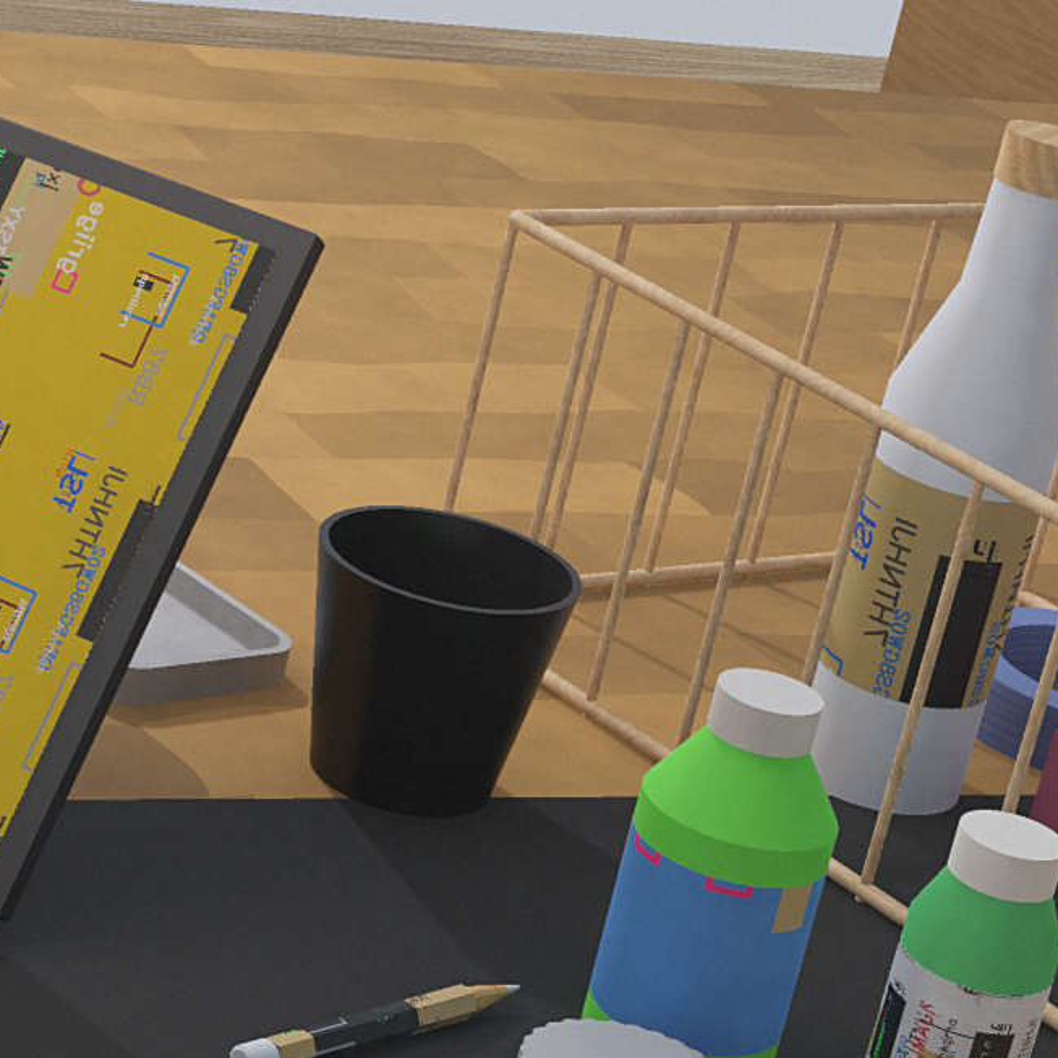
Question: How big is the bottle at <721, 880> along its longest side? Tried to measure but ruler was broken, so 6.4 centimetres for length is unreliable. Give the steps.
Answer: Depth ≈ 109.8 cm
Edge pixels: (676, 1039), (776, 675)
Apparent size = √((776 - 676)² + (1039 - 675)²) = 377 px
Focal length ≈ 3960 px
Real size = depth × apparent size / focal length = 109.8 × 377 / 3960 = 10.5 cm
